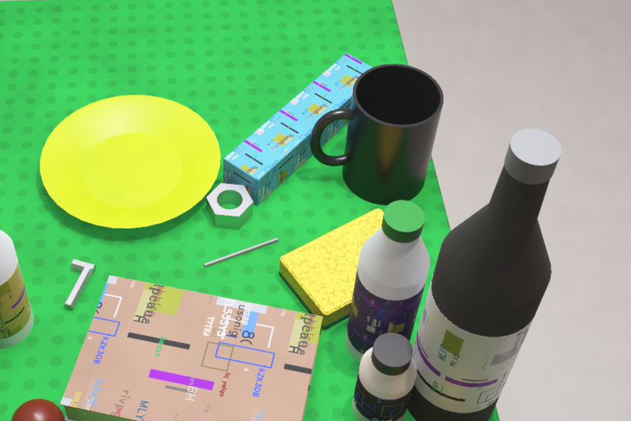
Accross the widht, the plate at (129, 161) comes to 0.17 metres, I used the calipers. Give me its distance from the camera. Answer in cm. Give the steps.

Real size ≈ 17.0 cm, as given
Opposite edges: (40, 171), (219, 151)
Size in pixels = √((219 - 40)² + (171 - 151)²) = 180 px
Focal length ≈ 980 px
Depth = focal length · real size / size in pixels = 980 · 17.0 / 180 = 92.6 cm
